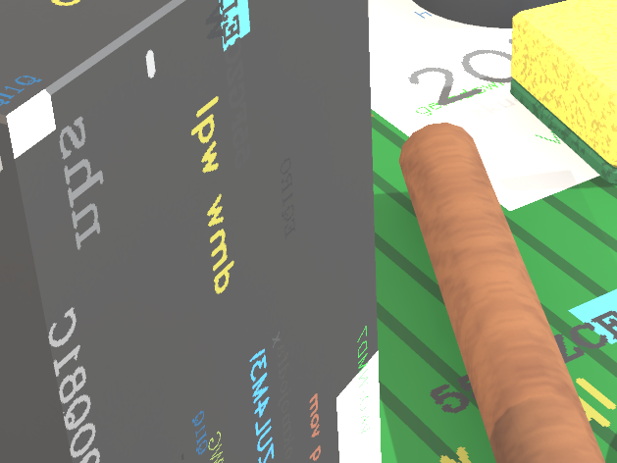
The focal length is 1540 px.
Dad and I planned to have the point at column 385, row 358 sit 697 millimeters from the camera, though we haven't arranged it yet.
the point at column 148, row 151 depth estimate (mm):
232
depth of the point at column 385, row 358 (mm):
426
